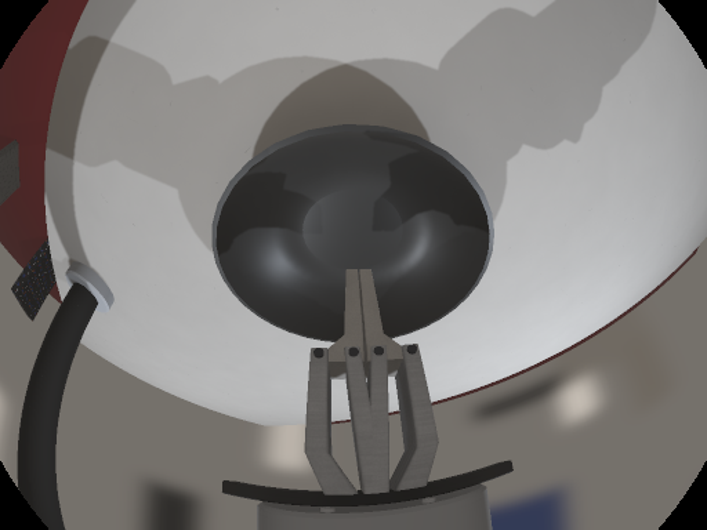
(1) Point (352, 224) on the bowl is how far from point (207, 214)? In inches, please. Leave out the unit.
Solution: 4.2
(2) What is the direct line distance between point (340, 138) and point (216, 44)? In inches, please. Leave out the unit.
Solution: 3.7
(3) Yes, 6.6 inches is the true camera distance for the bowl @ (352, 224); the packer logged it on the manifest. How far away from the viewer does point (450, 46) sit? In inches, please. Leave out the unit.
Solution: 3.5
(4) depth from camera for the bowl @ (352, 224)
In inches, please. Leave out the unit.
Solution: 6.6
